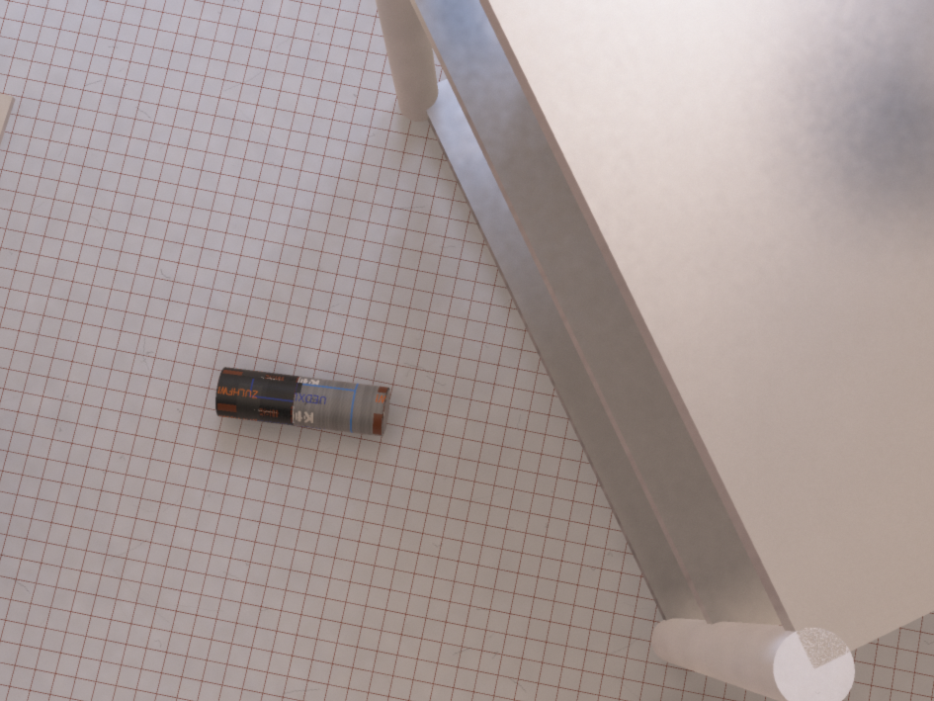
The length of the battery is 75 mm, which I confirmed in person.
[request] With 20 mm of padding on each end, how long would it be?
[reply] 115 mm
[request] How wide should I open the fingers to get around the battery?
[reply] 21 mm
